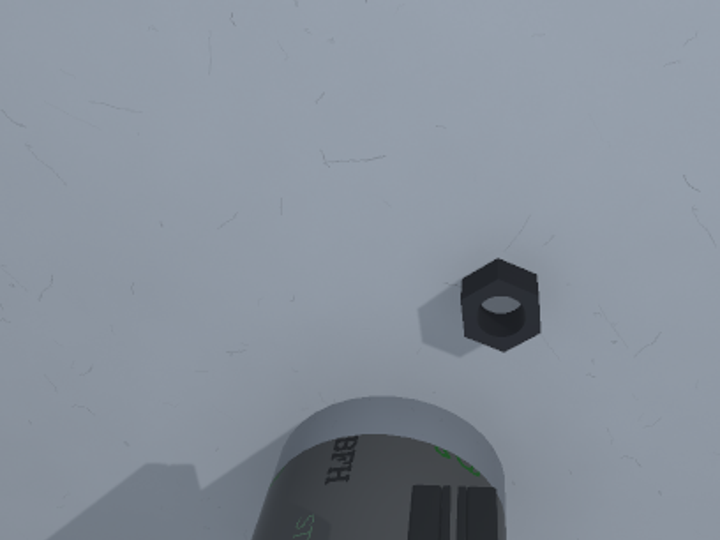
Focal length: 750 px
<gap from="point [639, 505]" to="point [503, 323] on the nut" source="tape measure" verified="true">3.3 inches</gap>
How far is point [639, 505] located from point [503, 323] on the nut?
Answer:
3.3 inches
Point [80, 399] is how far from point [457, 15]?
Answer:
6.3 inches
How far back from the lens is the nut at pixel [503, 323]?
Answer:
7.6 inches
